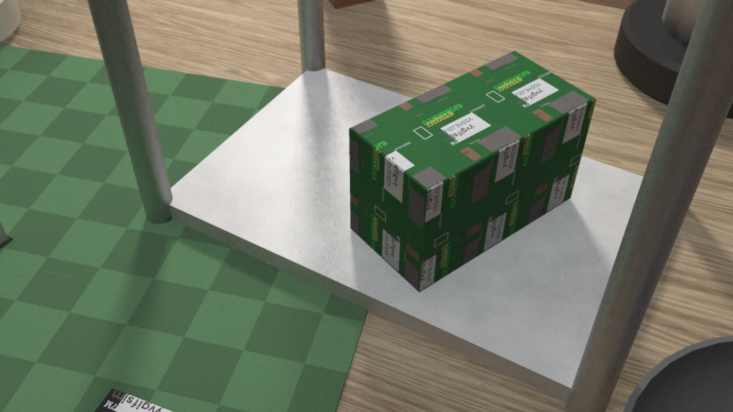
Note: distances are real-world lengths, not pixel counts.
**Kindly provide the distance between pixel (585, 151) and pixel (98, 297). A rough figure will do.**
Around 33 cm

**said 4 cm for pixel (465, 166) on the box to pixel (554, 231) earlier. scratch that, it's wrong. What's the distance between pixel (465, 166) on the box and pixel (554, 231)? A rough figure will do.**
Around 10 cm

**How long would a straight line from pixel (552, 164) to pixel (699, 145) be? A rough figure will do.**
Around 18 cm

